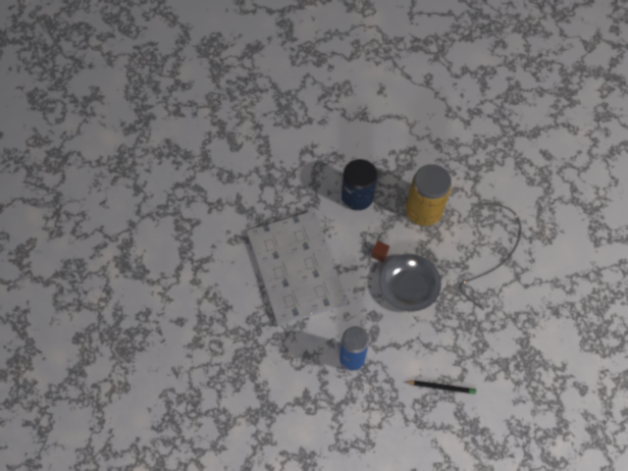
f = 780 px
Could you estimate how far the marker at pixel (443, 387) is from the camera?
~1.57m
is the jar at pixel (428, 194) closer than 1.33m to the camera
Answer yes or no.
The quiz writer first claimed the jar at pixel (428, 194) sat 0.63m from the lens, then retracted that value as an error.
no
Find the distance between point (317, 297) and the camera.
~1.64m
